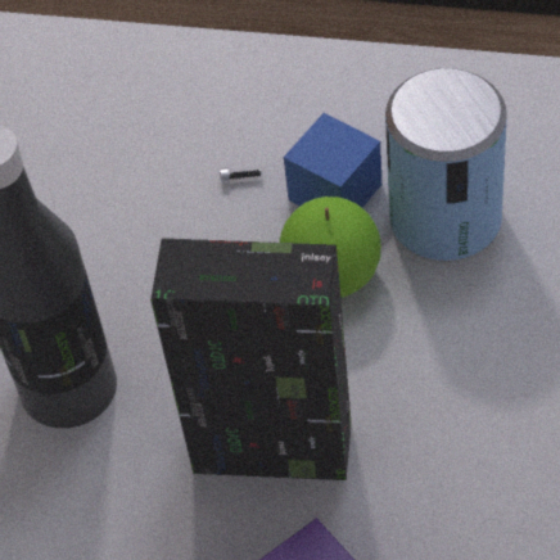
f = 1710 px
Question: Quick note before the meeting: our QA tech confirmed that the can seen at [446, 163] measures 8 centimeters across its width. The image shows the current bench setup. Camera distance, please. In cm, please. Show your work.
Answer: True size = 8.0 cm (given)
Edges: (388, 164), (504, 164)
Apparent size = 504 − 388 = 116 px
Depth = focal length × true size / apparent size = 1710 × 8.0 / 116 = 117.9 cm
